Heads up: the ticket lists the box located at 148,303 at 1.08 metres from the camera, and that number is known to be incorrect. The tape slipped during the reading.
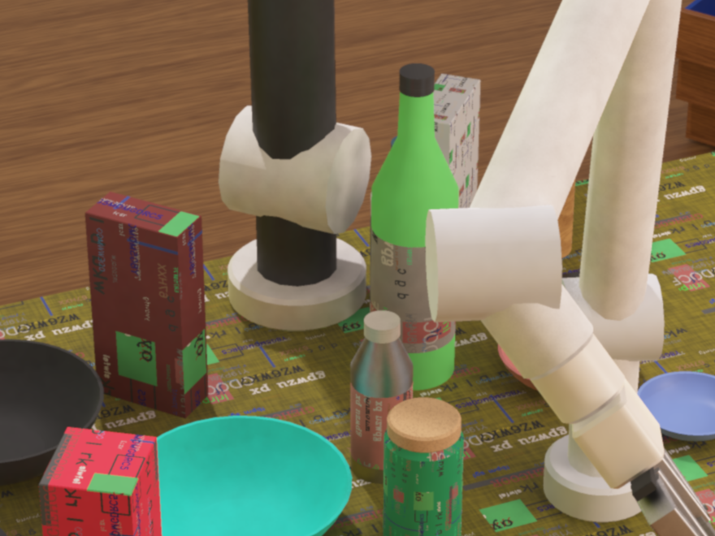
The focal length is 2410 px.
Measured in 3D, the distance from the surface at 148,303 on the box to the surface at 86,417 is 0.11 metres.
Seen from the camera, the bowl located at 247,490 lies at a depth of 2.03 metres.
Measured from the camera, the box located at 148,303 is 2.08 metres away.
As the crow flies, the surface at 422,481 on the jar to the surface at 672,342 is 0.42 metres.
